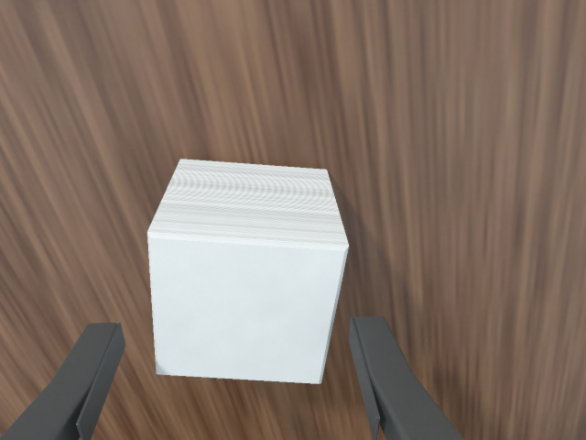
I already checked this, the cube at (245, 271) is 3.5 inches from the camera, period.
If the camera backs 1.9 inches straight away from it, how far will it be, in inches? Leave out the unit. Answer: 5.4
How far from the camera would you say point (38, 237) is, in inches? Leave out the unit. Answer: 5
